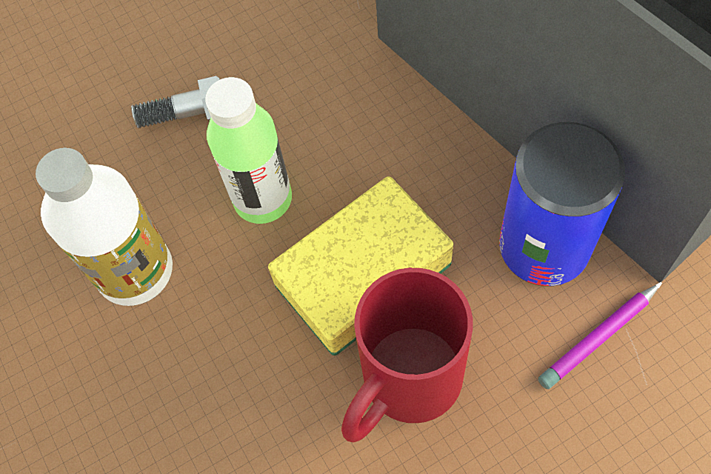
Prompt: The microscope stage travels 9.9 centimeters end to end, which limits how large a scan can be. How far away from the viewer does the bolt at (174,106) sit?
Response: approx. 69.5 centimeters

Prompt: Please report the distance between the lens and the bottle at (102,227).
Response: approx. 55.3 centimeters

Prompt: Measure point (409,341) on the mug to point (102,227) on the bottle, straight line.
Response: approx. 22.2 centimeters

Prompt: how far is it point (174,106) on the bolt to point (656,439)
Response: approx. 42.8 centimeters

